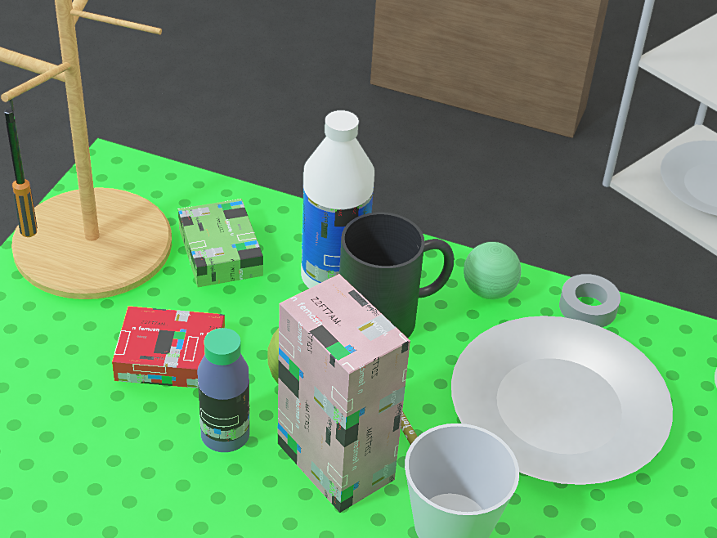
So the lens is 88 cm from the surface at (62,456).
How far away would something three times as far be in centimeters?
264 cm
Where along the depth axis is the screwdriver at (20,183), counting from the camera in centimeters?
About 88.5 cm
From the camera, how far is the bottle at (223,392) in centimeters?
About 84.7 cm
